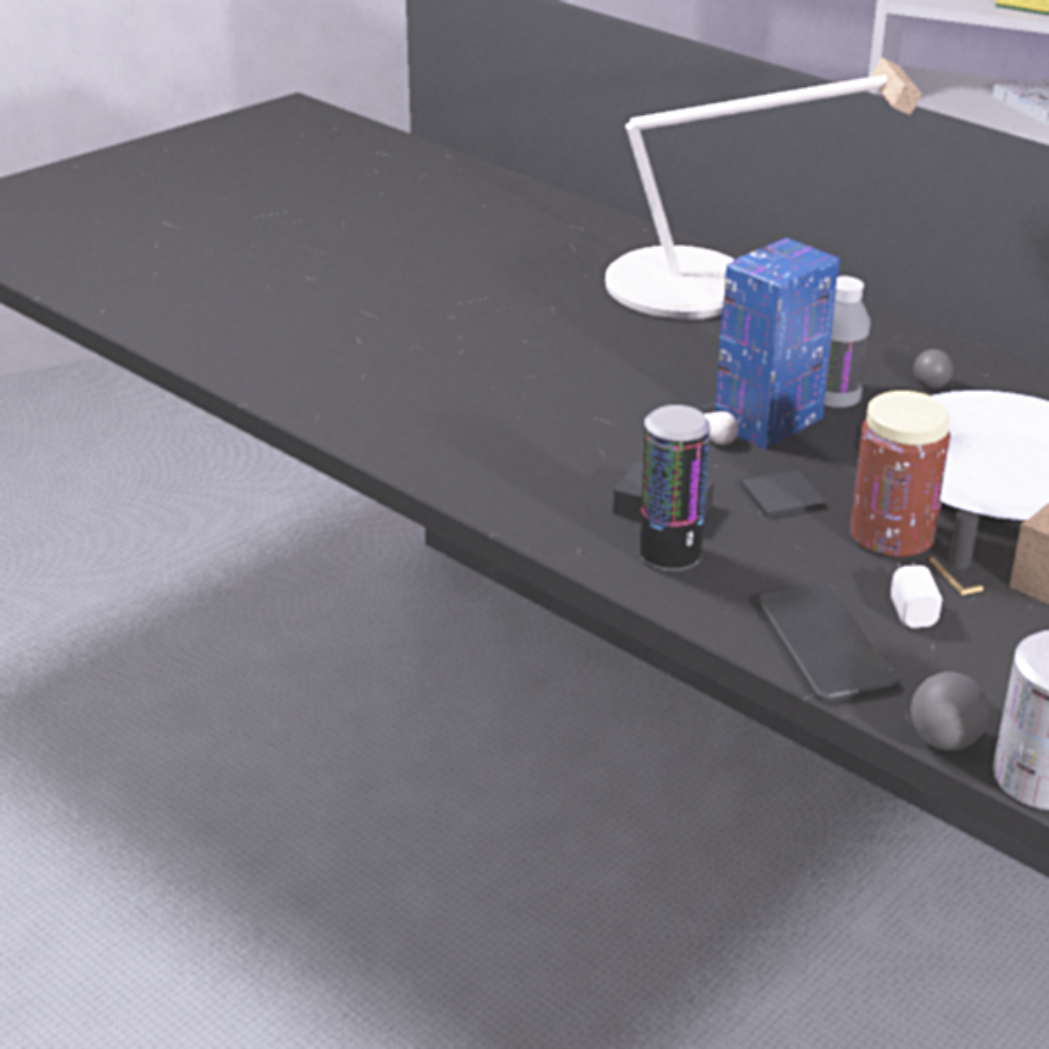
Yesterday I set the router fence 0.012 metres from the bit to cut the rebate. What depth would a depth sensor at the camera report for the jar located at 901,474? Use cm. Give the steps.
Real size ≈ 14.2 cm
Opposite edges: (891, 557), (911, 392)
Size in the image = √((911 − 891)² + (557 − 392)²) = 166 px
Focal length ≈ 1710 px
Depth = focal length × real size ÷ size in the image = 1710 × 14.2 ÷ 166 = 146.3 cm
